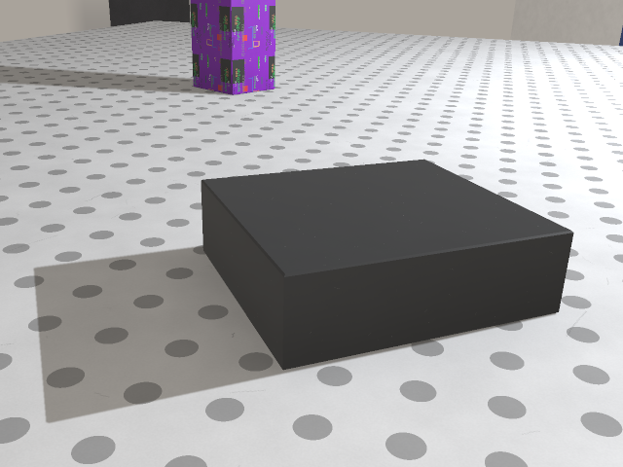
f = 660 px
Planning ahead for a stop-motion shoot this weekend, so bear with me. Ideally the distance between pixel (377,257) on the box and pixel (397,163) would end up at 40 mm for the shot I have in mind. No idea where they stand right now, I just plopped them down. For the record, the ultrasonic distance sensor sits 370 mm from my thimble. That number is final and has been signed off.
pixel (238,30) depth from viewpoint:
762 mm
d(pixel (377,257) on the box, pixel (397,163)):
135 mm
